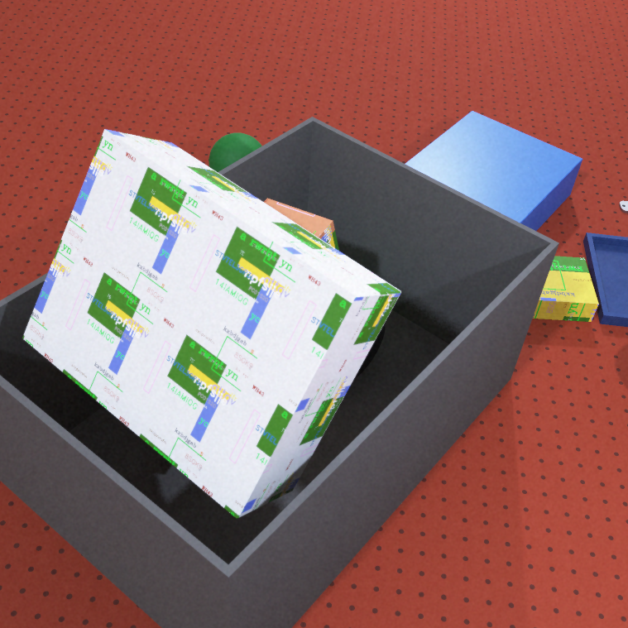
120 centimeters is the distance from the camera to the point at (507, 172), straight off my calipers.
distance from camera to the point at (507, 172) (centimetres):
120
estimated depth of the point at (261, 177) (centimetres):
95.9
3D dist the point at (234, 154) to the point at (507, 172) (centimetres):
40.5
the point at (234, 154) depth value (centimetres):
117.8
